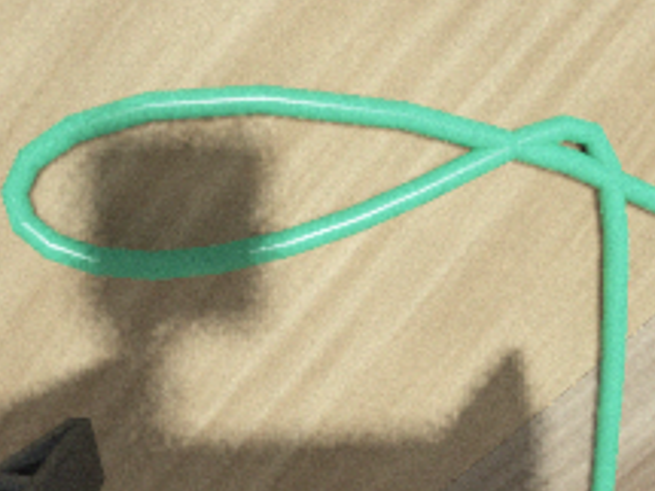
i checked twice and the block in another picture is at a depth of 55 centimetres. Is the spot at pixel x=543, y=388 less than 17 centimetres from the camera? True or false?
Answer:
False.
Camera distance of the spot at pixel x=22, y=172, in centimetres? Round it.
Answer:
~16 centimetres.
